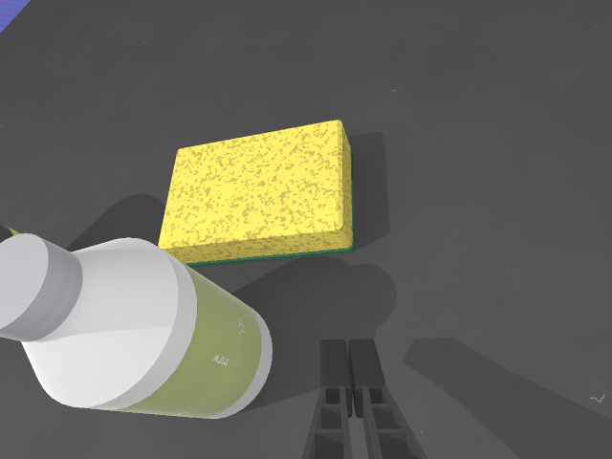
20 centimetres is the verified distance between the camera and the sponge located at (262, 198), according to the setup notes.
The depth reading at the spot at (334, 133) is 20.4 centimetres.
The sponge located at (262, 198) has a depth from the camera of 20 centimetres.
